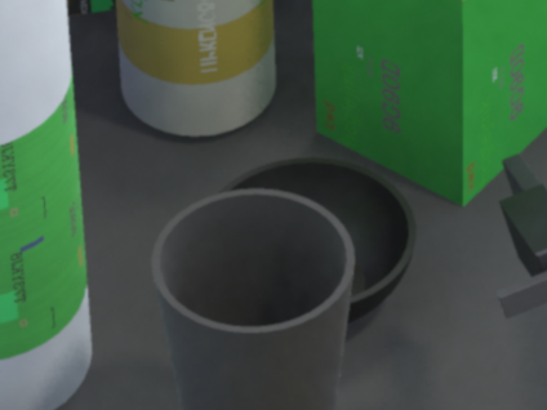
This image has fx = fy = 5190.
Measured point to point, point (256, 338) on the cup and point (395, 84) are 0.21 m apart.
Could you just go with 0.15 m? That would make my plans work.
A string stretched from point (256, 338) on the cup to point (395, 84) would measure 0.21 m.
